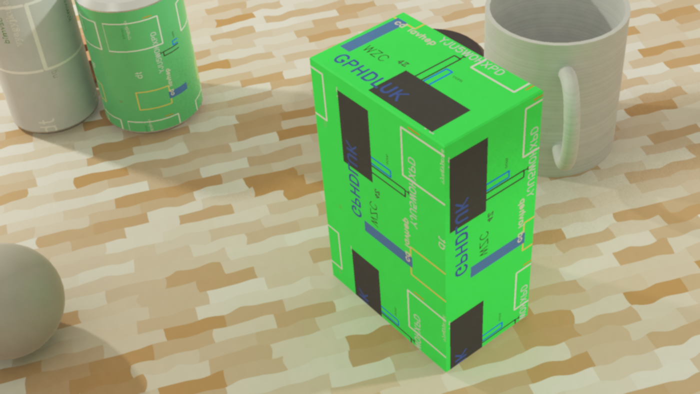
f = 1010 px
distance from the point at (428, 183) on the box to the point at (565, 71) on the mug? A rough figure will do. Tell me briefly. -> About 18 cm.
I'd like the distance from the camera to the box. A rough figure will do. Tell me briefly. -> It's about 48 cm away.
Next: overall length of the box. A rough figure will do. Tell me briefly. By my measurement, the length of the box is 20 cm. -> No need to estimate: it's 20 cm.
